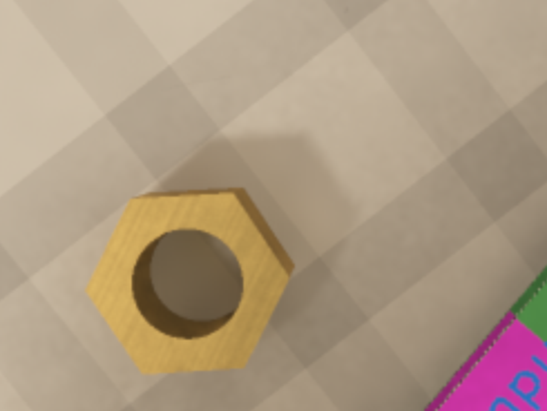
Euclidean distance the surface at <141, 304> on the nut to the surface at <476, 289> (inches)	3
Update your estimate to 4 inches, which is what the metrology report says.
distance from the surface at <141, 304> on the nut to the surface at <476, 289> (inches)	4
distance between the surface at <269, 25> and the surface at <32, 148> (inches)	3
